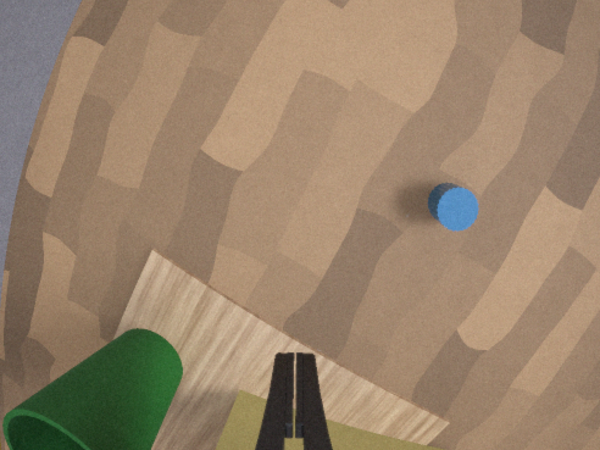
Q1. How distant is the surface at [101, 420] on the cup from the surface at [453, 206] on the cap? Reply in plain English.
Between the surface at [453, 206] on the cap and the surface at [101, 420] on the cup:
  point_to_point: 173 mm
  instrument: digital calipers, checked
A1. The distance from the surface at [453, 206] on the cap to the surface at [101, 420] on the cup is 173 mm.

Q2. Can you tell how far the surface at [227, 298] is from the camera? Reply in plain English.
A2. In camera coordinates, the surface at [227, 298] has a depth of 201 mm.

